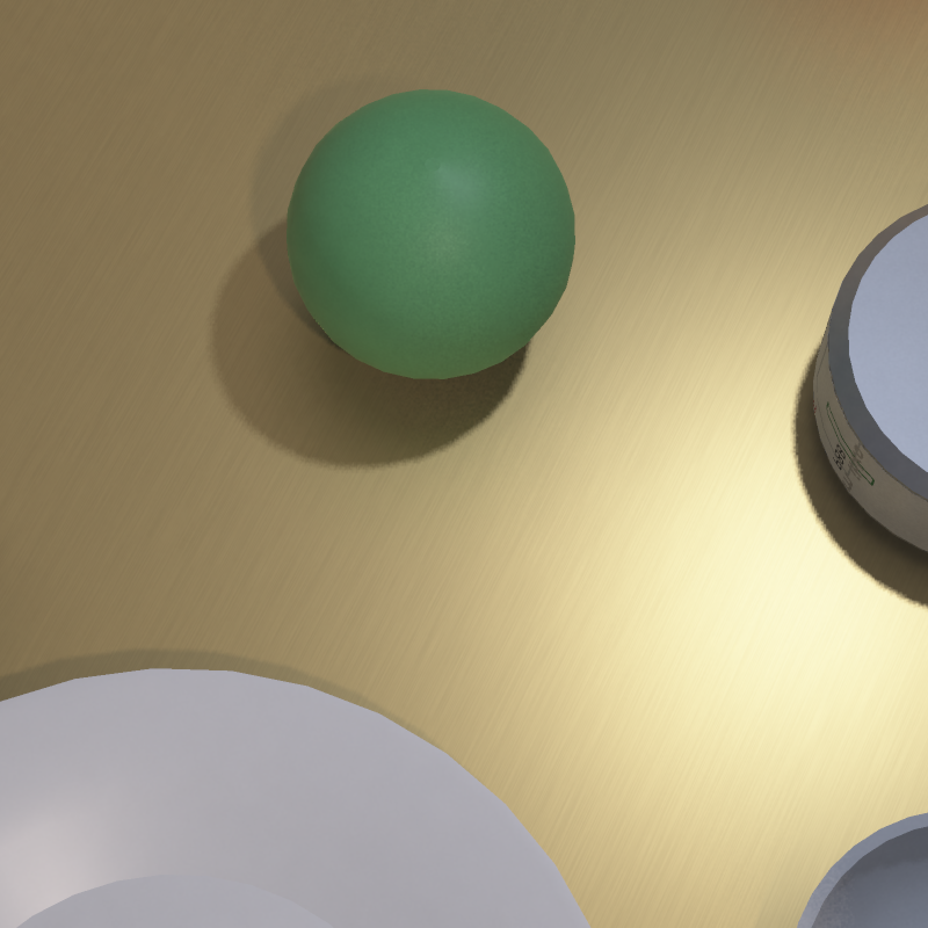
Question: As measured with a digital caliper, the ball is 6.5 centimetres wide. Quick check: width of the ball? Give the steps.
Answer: Real size = 6.5 cm (your figure)
Answer: 6.5 cm
